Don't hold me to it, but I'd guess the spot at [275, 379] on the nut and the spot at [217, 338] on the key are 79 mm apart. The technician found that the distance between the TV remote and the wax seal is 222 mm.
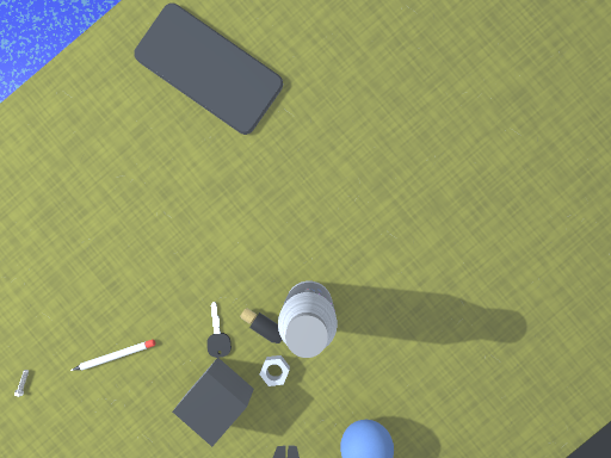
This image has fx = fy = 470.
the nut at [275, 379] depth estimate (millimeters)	462
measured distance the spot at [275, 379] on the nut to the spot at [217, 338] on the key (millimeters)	71
